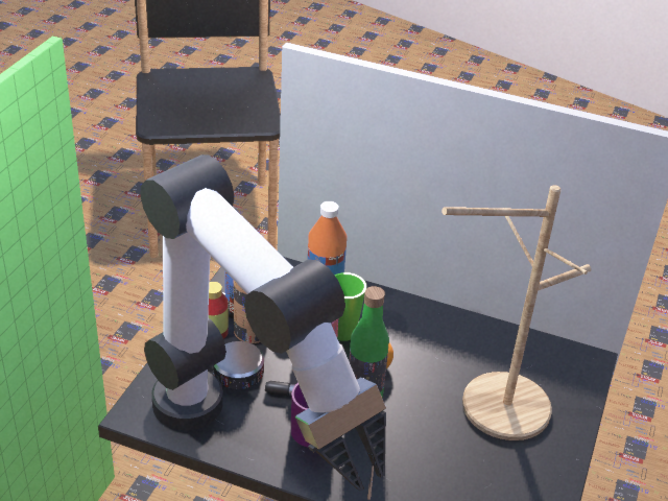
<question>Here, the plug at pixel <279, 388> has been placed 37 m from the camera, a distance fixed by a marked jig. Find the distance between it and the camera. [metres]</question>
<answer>That 37 m doesn't fit this picture. I'd estimate 1.69 m.</answer>
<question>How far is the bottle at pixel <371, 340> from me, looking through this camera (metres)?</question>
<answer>1.59 m</answer>
